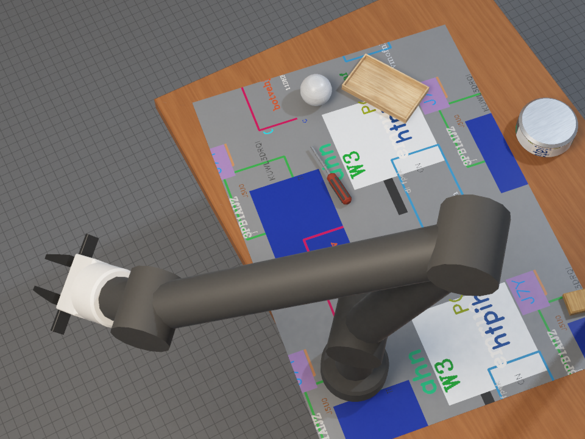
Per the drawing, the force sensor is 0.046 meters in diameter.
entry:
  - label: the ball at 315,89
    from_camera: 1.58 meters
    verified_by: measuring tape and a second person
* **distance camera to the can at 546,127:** 1.56 meters.
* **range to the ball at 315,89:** 1.58 meters.
